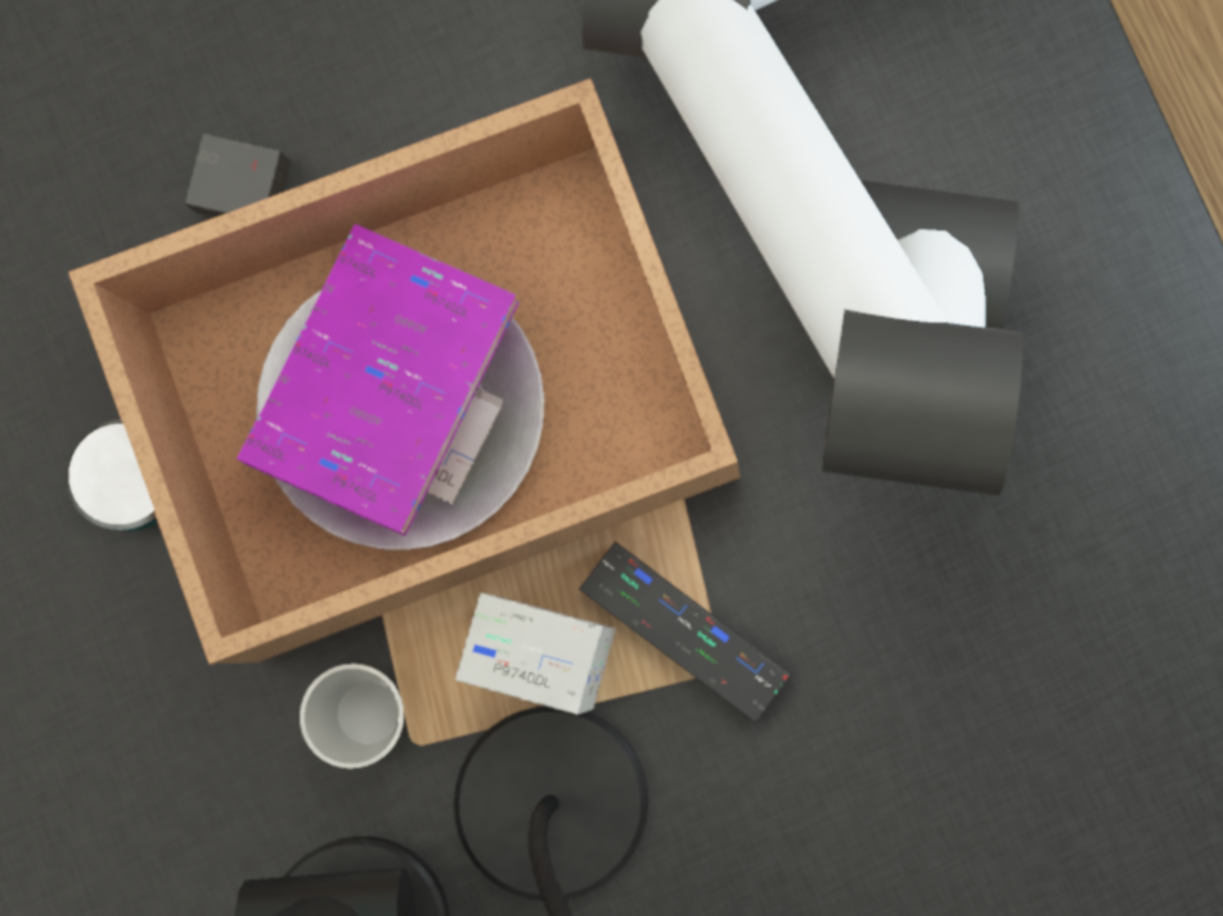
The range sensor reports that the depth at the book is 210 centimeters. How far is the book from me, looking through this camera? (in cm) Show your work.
Depth: about 210.0 cm (your figure)
No estimate is needed, so the answer is 210.0 cm.
